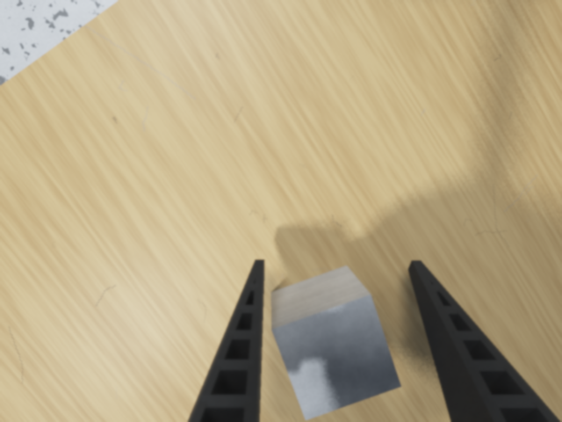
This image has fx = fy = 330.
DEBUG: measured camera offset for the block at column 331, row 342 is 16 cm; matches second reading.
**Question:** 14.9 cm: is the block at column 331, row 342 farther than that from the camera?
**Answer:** yes

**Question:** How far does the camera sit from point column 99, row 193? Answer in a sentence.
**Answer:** Point column 99, row 193 is at a depth of 19.8 cm.

